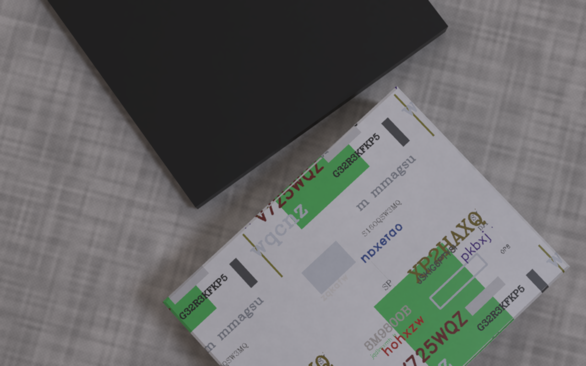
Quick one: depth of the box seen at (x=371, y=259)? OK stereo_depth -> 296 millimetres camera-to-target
296 millimetres
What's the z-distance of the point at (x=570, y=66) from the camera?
334 millimetres
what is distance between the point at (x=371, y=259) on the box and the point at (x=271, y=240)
30 millimetres
